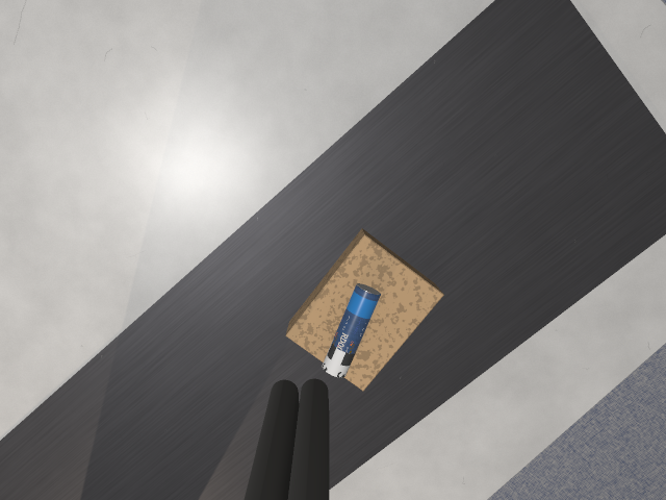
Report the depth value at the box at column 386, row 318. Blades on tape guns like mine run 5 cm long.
33.1 cm
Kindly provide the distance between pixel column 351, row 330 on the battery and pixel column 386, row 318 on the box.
3.2 cm
